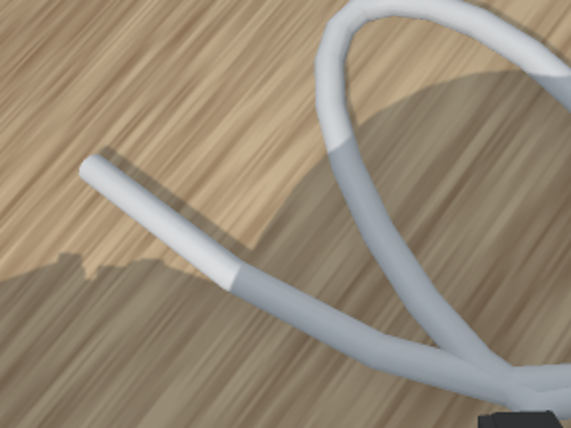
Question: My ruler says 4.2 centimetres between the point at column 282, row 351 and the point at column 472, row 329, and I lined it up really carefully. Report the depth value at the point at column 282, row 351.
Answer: Depth: 16.8 centimetres.

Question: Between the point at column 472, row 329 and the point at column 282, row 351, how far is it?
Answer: According to the information above, 4.2 centimetres.

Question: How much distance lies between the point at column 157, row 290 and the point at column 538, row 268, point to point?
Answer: It comes to 8.8 centimetres.

